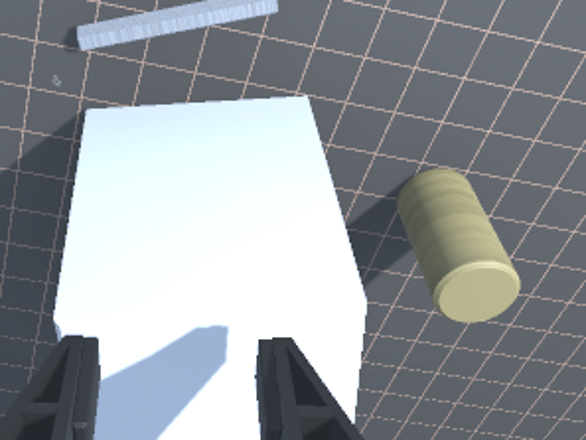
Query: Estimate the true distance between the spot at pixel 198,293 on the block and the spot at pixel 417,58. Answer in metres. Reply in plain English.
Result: Around 0.084 meters, point to point.
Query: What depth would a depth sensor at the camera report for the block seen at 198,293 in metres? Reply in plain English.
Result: Somewhere near 0.136 meters.
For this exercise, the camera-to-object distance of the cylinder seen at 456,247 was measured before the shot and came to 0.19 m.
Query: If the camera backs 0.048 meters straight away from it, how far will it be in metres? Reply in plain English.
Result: That would be 0.238 meters.
